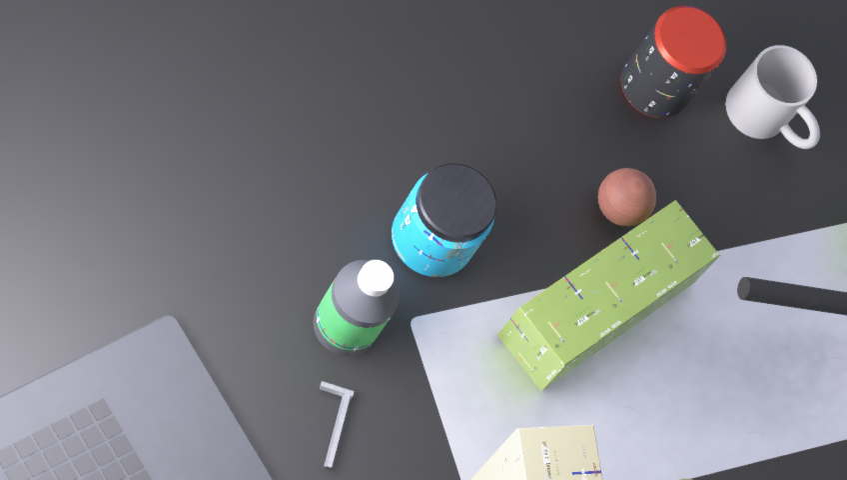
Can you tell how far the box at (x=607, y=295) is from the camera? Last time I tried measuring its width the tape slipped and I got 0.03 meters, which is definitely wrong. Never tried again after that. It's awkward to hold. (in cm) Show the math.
Actual size ≈ 7.3 cm
Opposite edges: (585, 262), (630, 326)
Apparent size = √((630 − 585)² + (326 − 262)²) = 78 px
Focal length ≈ 2580 px
Distance = focal length × actual size / apparent size = 2580 × 7.3 / 78 = 241.5 cm
